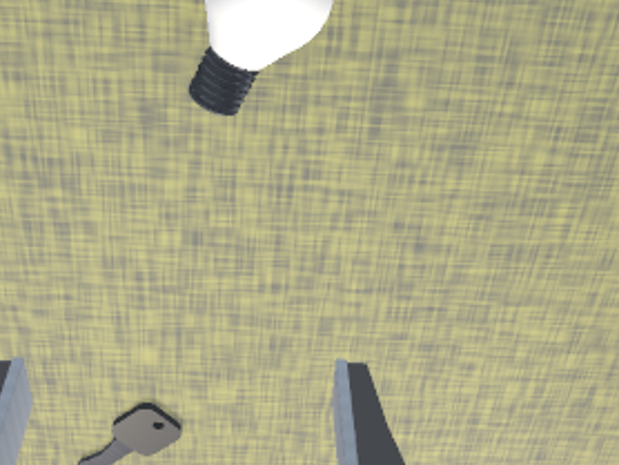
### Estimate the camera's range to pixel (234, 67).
About 0.2 m

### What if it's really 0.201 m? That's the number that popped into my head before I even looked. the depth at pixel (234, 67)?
About 0.2 m

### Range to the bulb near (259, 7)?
About 0.183 m

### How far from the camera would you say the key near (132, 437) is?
About 0.301 m

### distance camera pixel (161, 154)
About 0.238 m

